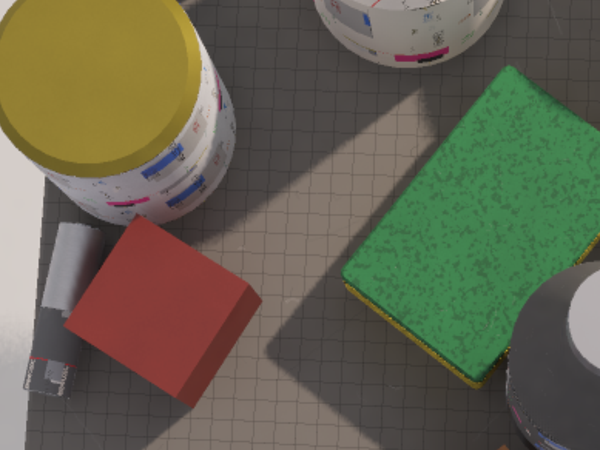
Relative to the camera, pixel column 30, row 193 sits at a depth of 174.2 cm.
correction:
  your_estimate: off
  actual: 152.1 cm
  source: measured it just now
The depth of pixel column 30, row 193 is 152.1 cm.
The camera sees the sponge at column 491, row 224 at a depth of 69 cm.
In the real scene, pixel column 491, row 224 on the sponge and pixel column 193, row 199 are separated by 9.9 cm, point to point.
